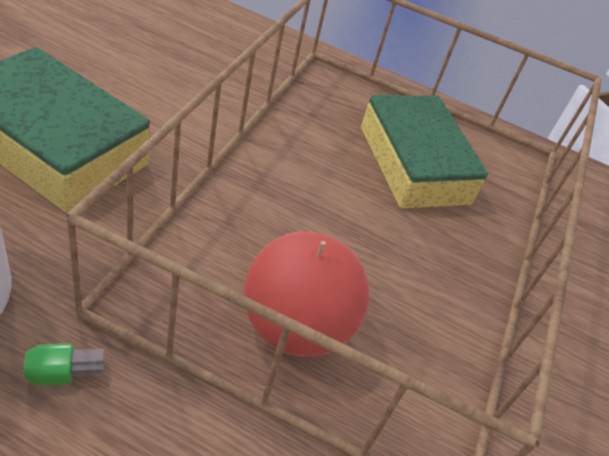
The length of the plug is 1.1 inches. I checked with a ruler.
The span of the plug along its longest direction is 1.1 inches.
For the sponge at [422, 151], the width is 2 inches.
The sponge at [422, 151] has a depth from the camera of 13.8 inches.
